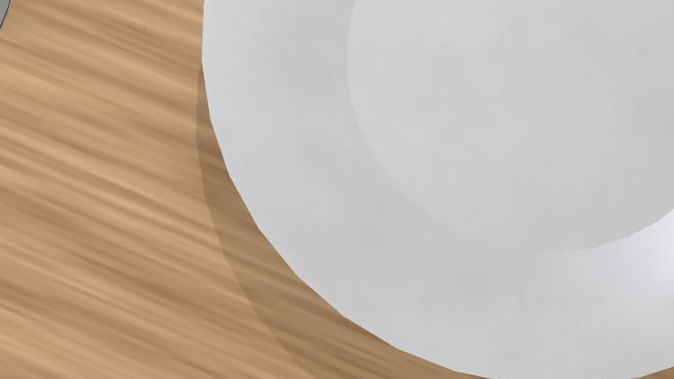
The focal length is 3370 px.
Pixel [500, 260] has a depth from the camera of 1.29 metres.
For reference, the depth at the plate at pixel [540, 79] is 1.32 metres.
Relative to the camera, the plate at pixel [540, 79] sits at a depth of 1.32 metres.
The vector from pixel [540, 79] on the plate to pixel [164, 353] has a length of 0.18 metres.
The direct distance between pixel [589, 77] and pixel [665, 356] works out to 0.12 metres.
